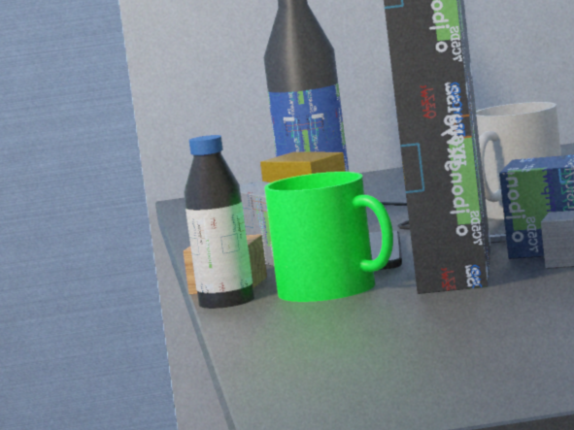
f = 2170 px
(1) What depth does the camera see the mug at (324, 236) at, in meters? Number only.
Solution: 1.95
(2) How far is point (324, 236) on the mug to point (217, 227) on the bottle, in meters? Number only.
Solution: 0.1
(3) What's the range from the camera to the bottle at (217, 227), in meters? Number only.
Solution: 1.97
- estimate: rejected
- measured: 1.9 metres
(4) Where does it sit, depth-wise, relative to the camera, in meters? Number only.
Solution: 1.9
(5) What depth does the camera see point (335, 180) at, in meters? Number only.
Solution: 1.95
